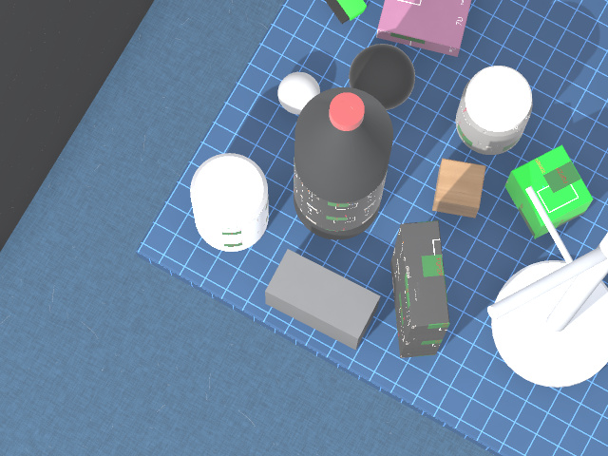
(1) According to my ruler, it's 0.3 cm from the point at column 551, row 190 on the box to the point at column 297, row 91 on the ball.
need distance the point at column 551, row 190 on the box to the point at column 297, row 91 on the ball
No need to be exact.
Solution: 0.3 cm can't be right. It looks like about 0.3 metres.
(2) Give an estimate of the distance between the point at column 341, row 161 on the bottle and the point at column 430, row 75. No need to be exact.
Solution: about 0.3 metres
